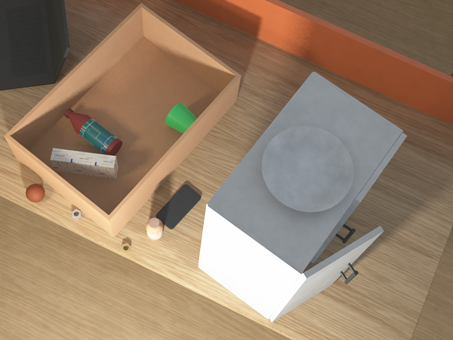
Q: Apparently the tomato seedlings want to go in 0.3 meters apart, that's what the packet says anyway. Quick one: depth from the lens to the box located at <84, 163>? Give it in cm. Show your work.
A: Physical size ≈ 20.0 cm
Opposite edges: (50, 159), (118, 167)
Size in the image = √((118 − 50)² + (167 − 159)²) = 68 px
Focal length ≈ 700 px
Distance from the camera = focal length × physical size ÷ size in the image = 700 × 20.0 ÷ 68 = 205.9 cm
